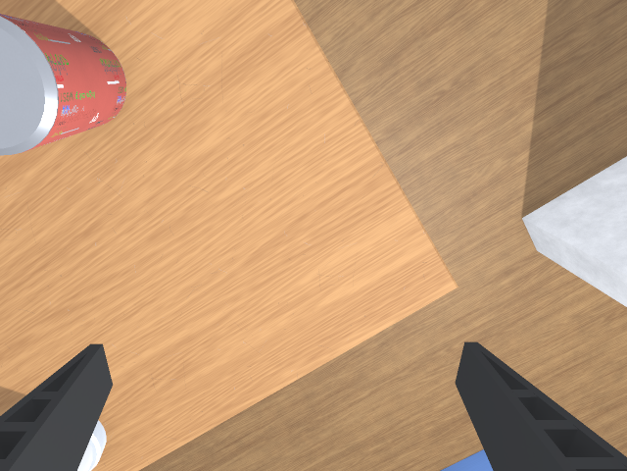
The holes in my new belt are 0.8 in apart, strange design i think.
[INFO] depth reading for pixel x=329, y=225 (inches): 14.1
